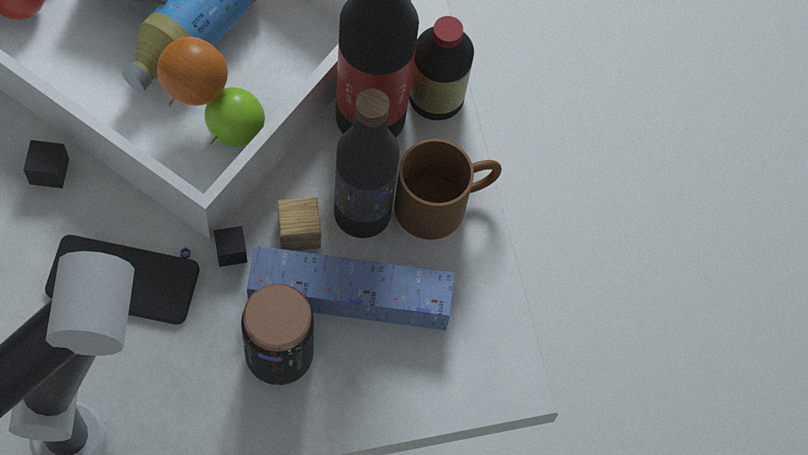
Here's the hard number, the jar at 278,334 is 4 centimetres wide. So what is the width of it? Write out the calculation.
Actual size = 4.0 cm, as given
There's nothing to calculate: the width is 4.0 cm.
